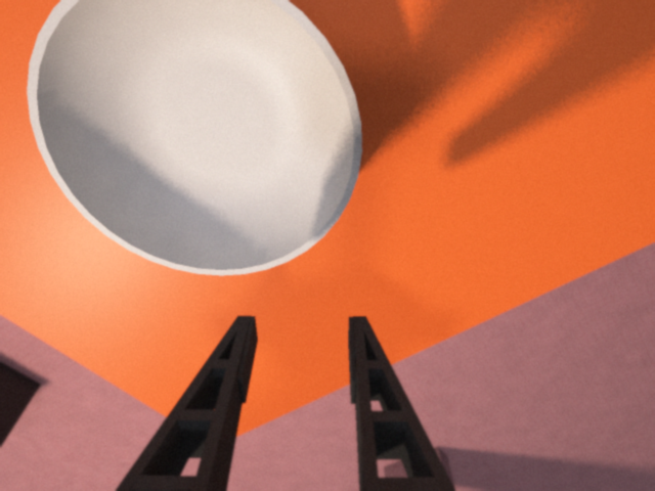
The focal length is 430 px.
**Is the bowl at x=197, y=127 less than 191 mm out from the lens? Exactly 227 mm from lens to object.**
nope

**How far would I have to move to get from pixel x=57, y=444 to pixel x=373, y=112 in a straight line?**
2248 mm

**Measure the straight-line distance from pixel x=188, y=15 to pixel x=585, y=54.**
189 mm

